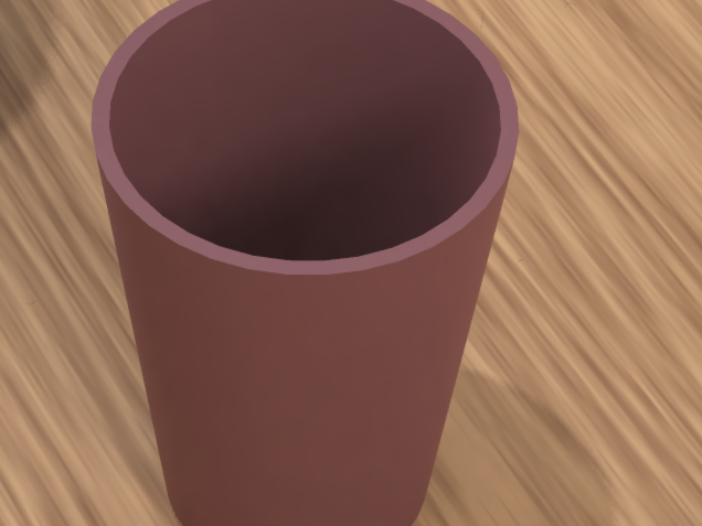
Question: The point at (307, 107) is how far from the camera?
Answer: The point at (307, 107) sits about 0.548 m away.

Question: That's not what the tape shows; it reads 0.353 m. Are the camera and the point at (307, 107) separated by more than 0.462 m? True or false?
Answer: False

